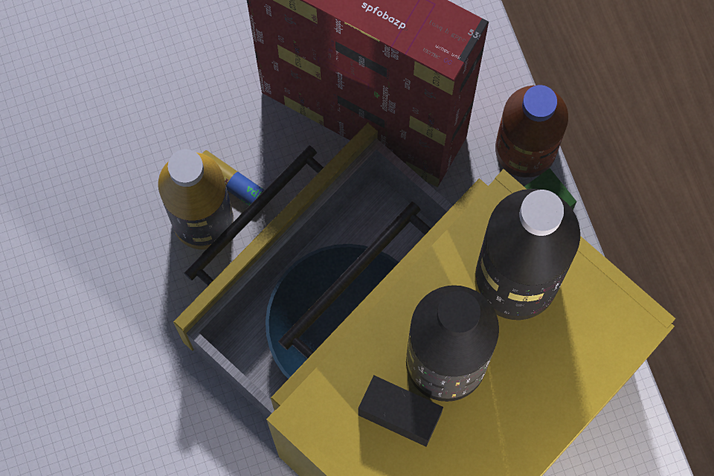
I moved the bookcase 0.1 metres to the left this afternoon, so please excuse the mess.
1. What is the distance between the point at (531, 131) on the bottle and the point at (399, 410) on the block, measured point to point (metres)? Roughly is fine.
0.3 metres
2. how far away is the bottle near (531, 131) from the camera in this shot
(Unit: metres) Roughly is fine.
1.6 metres
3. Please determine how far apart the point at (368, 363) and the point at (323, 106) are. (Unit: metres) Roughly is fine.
0.3 metres
